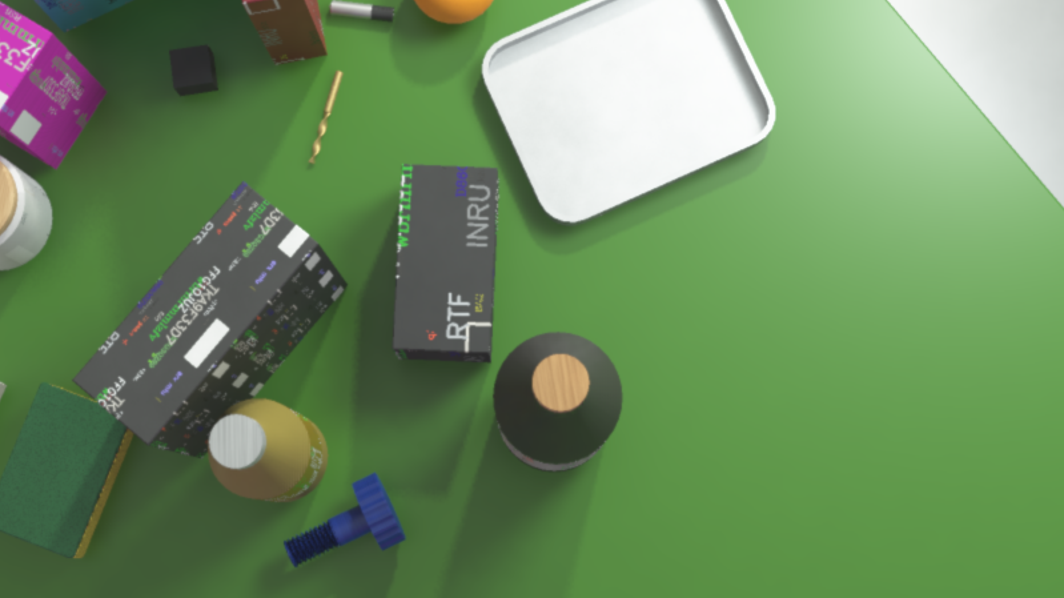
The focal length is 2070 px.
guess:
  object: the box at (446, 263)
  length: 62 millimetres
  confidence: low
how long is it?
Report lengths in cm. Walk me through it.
Distance from the camera: about 134.0 cm
Edges: (441, 360), (449, 167)
Span in the image = sqrt((449 - 441)^2 + (360 - 167)^2) = 193 px
Actual span = distance from the camera * span in the image / focal length = 134.0 * 193 / 2070 = 12.5 cm
